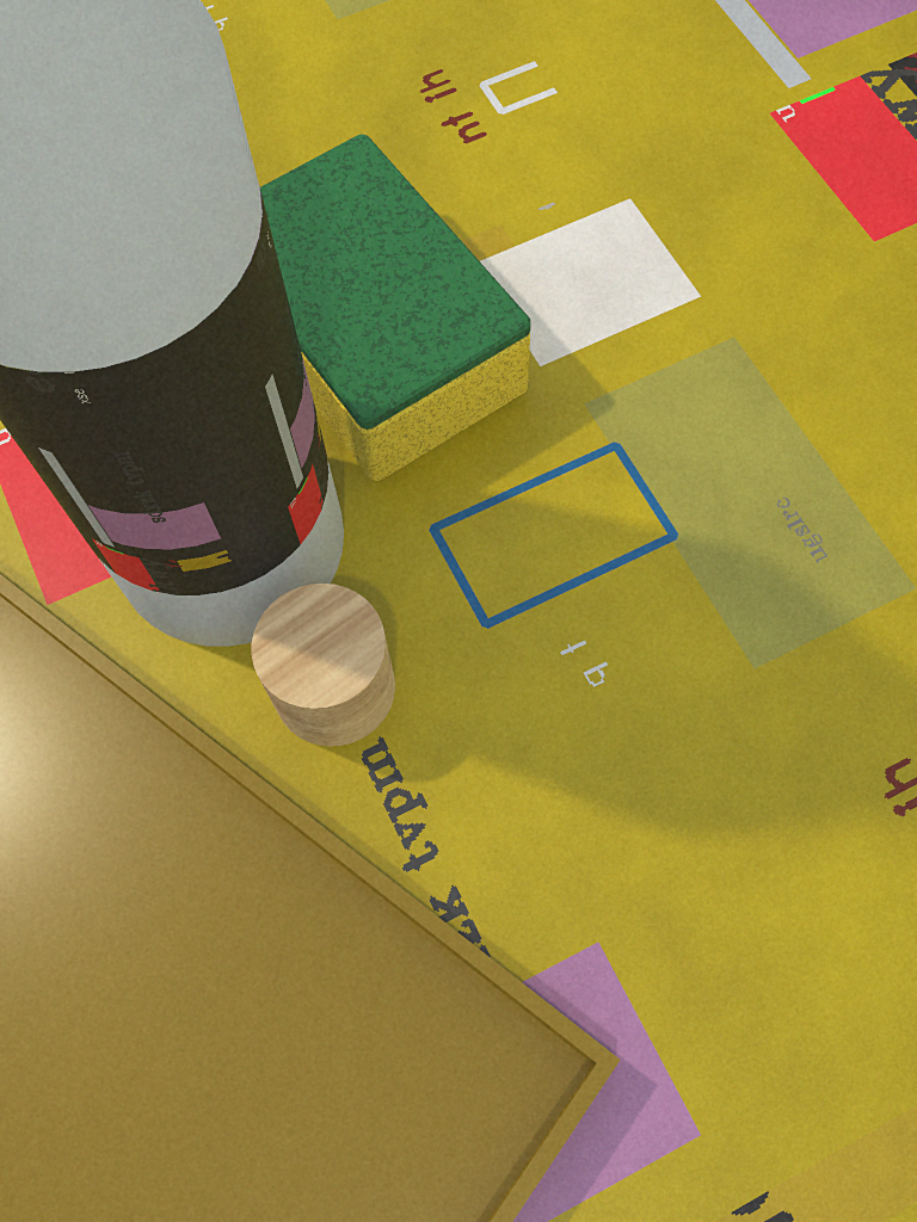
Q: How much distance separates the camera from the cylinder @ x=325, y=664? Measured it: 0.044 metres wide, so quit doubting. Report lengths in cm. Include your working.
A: Real size ≈ 4.4 cm (given)
Opposite edges: (268, 693), (385, 634)
Size in the image = √((385 - 268)² + (693 - 634)²) = 131 px
Focal length ≈ 1170 px
Distance = focal length · real size / size in the image = 1170 · 4.4 / 131 = 39.3 cm
